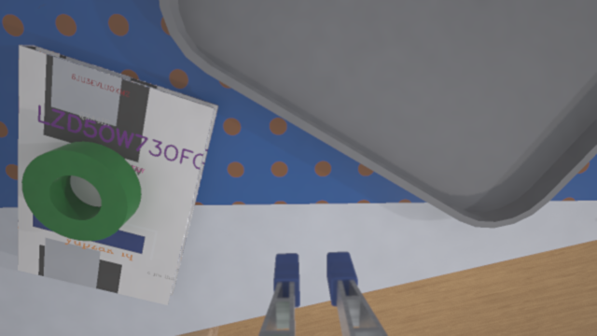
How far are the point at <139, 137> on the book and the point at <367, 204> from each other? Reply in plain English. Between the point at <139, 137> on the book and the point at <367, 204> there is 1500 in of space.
It looks closer to 6.7 in, so I'd double-check that 1500 in.
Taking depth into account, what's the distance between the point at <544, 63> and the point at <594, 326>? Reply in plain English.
About 82.5 in, straight-line.
